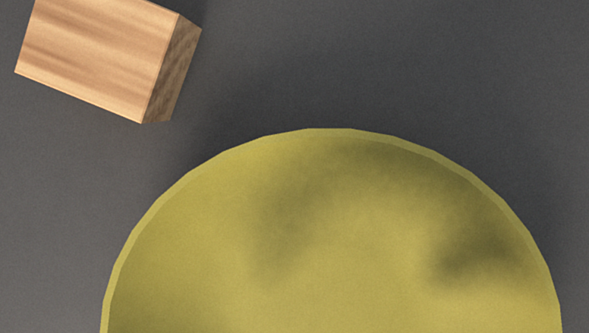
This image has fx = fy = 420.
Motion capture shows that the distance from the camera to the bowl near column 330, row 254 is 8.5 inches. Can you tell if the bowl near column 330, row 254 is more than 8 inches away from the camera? yep
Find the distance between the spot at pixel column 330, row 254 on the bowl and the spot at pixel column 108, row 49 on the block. roughly 5.5 inches
